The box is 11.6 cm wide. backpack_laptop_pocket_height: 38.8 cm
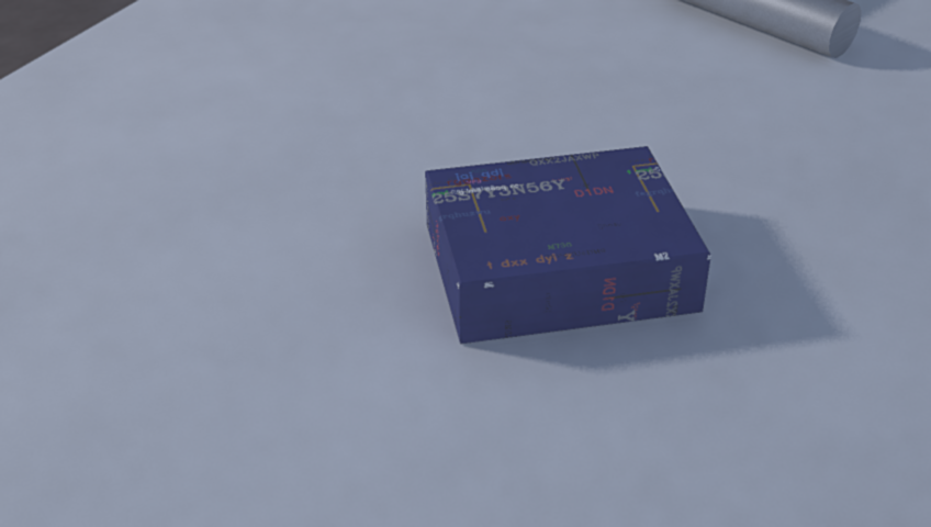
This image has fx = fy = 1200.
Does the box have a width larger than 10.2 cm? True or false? true
